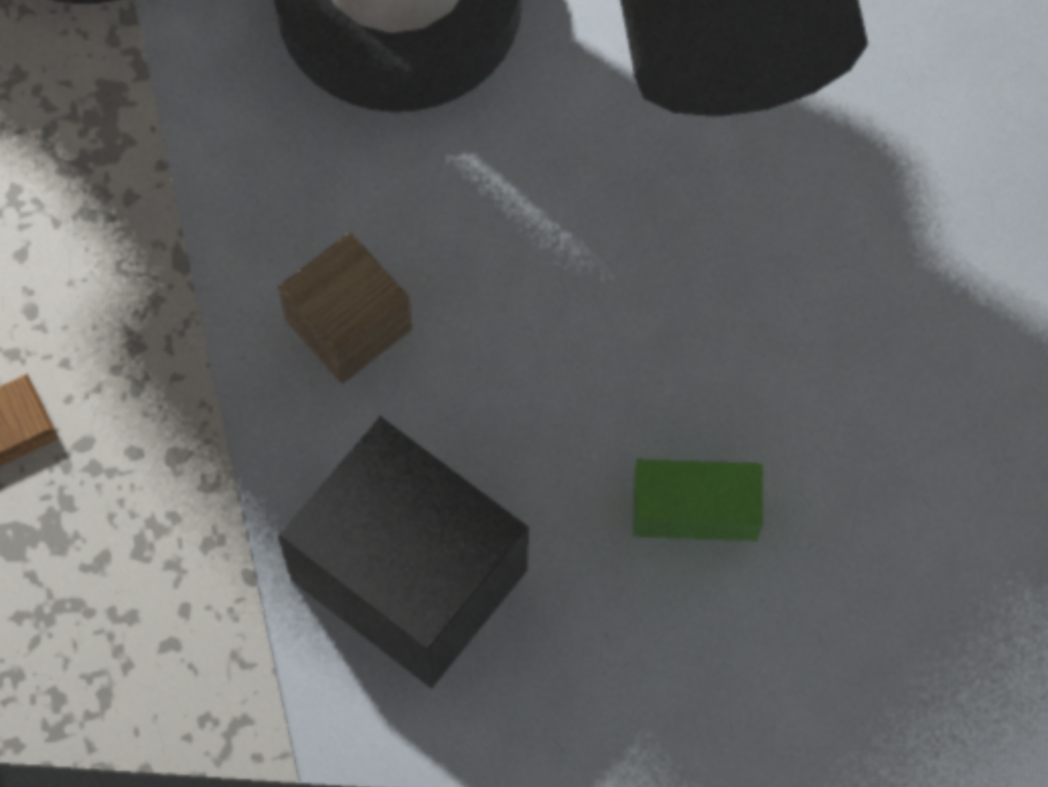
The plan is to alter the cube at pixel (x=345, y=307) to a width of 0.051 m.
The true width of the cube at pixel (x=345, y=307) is 0.045 m.
